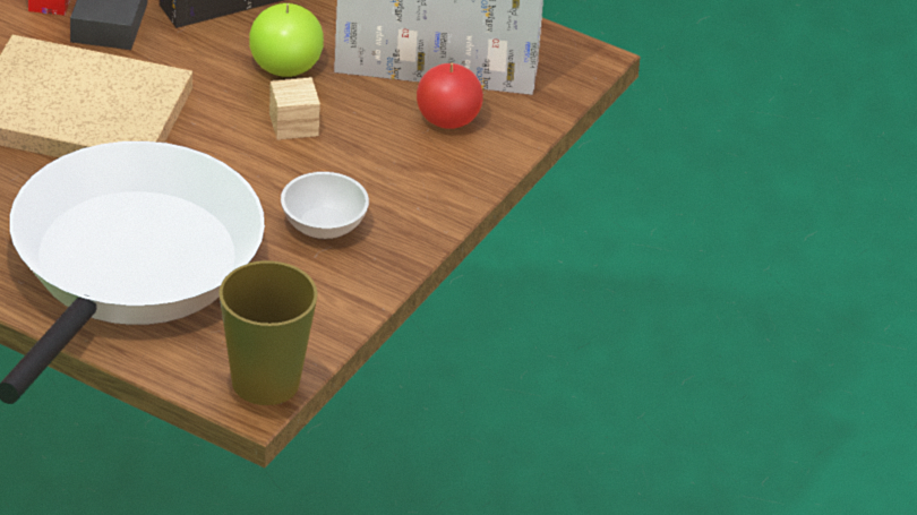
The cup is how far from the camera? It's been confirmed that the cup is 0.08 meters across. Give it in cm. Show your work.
Real span ≈ 8.0 cm (your figure)
Endpoints: (225, 338), (310, 326)
Span in pixels = √((310 − 225)² + (338 − 326)²) = 86 px
Focal length ≈ 3890 px
Depth = focal length × real span ÷ span in pixels = 3890 × 8.0 ÷ 86 = 361.9 cm
